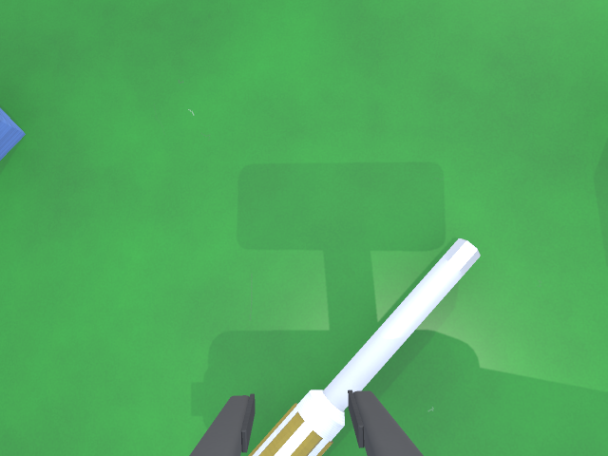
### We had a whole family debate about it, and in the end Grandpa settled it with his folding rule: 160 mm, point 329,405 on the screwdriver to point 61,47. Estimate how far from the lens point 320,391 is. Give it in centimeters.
Approximately 13.9 centimetres.

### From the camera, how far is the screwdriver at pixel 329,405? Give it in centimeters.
Approximately 13.5 centimetres.

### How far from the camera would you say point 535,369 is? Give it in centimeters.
Approximately 14.1 centimetres.

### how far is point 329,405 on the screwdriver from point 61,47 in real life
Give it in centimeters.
16 centimetres.

